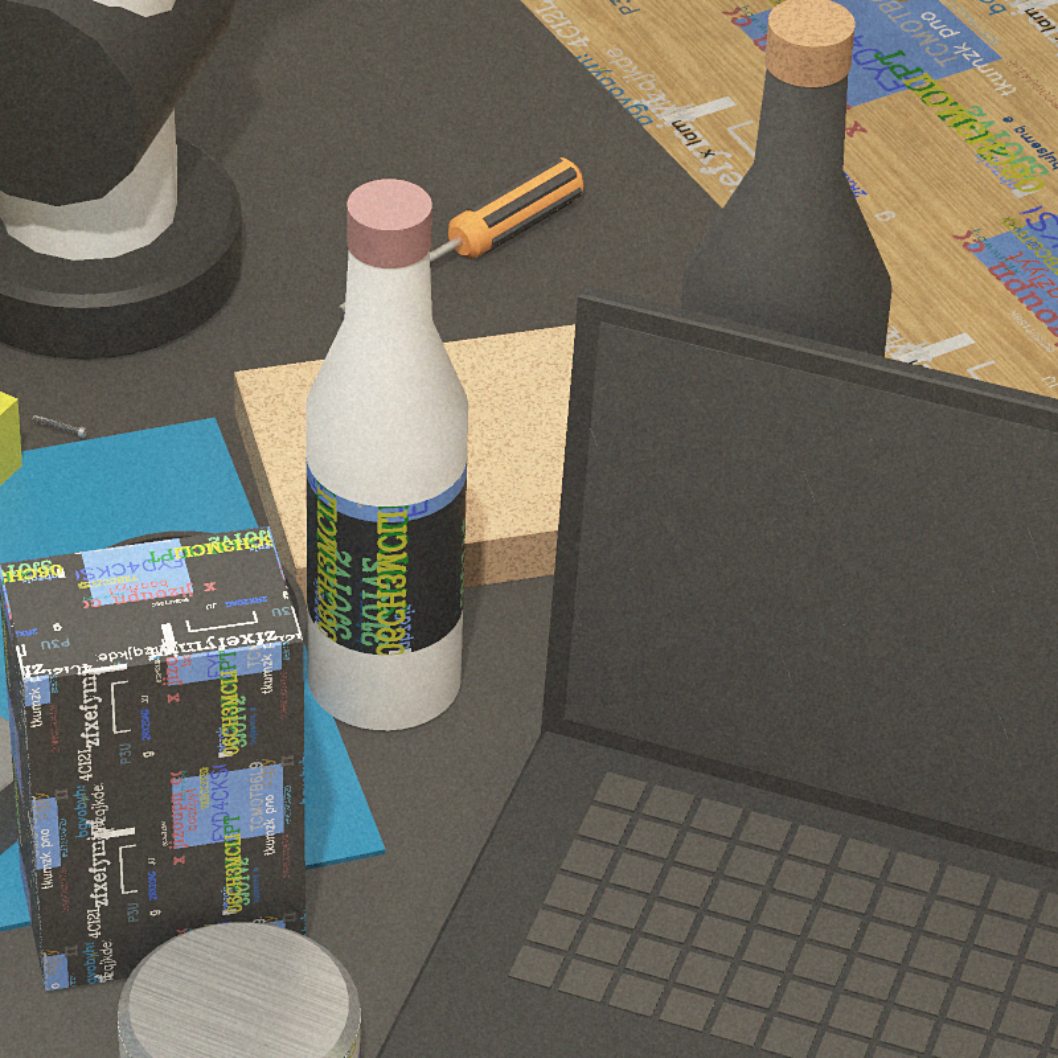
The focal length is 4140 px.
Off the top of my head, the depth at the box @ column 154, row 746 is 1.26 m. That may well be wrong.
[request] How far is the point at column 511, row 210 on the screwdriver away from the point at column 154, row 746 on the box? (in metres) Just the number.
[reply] 0.47
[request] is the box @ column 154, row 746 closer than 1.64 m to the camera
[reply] Yes.
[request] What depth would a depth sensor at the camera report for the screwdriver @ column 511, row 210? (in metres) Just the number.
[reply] 1.82
